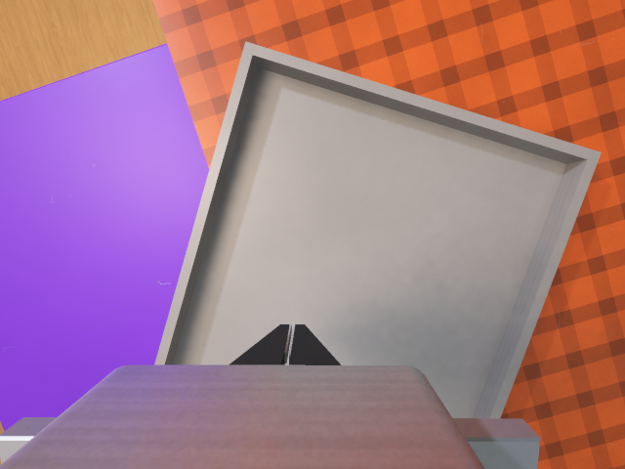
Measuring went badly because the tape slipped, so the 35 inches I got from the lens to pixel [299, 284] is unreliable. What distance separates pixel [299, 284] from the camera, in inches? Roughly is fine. Depth: 6 inches.
